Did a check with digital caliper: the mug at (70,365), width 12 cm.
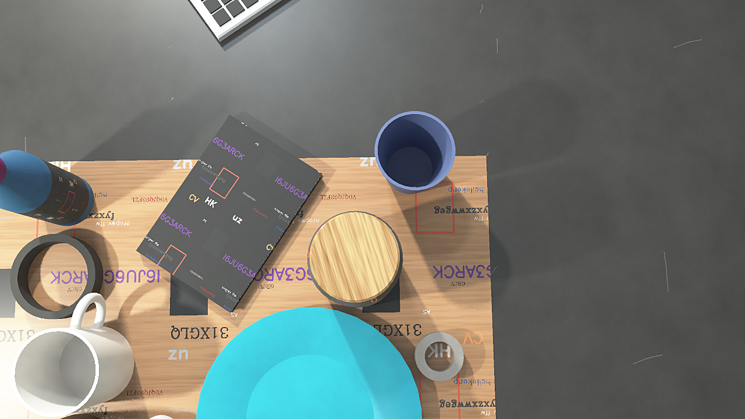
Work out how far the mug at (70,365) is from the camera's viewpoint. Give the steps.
True span ~ 12.0 cm (your figure)
Edges: (23, 404), (118, 332)
Span in pixels = sqrt((118 - 23)**2 + (404 - 332)**2) = 119 px
Focal length ~ 730 px
Depth = focal length * true span / span in pixels = 730 * 12.0 / 119 = 73.6 cm
